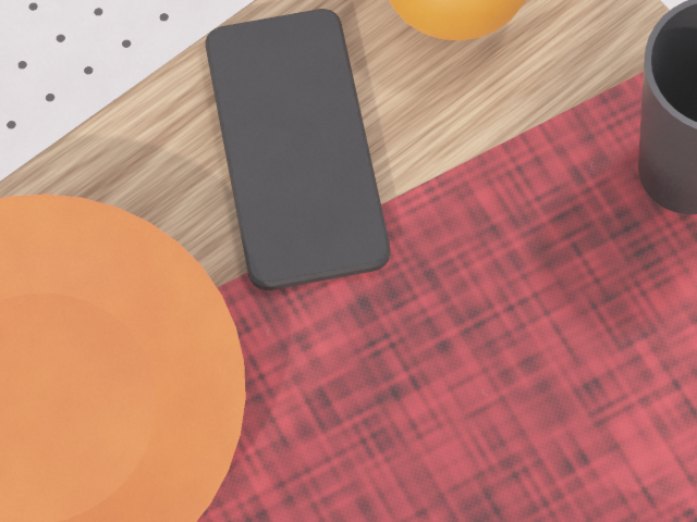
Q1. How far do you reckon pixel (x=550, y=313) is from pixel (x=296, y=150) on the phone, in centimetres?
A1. About 14.7 centimetres.

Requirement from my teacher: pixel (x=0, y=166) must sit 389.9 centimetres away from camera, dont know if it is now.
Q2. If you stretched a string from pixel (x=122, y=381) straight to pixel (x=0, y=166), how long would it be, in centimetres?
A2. About 95.6 centimetres.

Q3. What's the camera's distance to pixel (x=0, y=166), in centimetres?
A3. About 184.4 centimetres.

